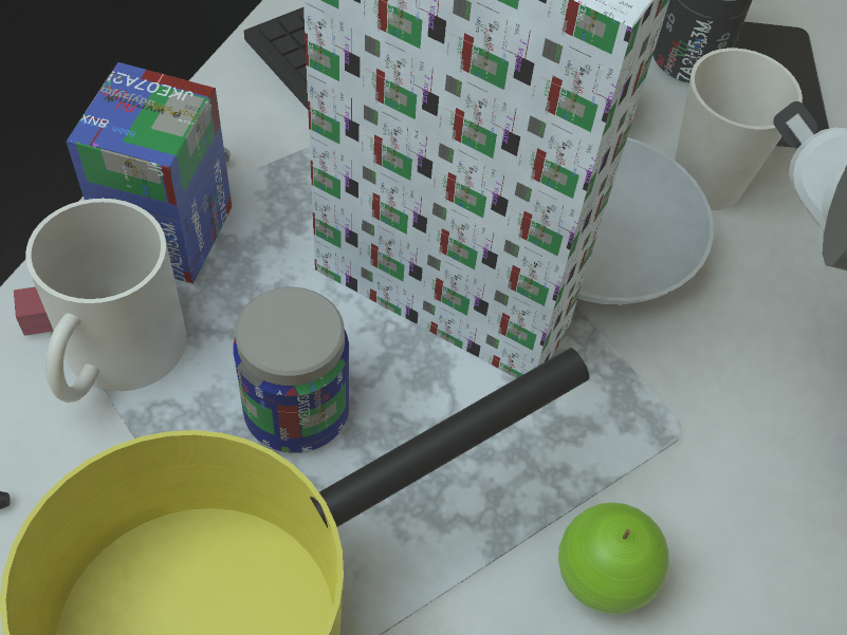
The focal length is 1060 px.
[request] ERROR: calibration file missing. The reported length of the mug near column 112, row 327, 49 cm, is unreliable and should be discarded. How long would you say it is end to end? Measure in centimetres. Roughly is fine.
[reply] Approx. 12 cm.
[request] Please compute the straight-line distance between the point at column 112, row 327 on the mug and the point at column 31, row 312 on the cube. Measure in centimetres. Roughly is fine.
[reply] Approx. 10 cm.
